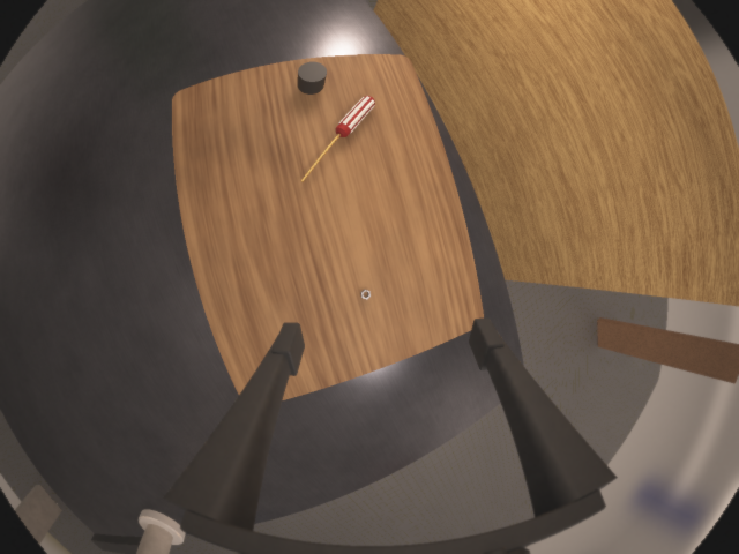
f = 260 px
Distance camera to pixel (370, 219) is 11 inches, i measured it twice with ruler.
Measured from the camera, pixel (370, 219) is 11 inches away.
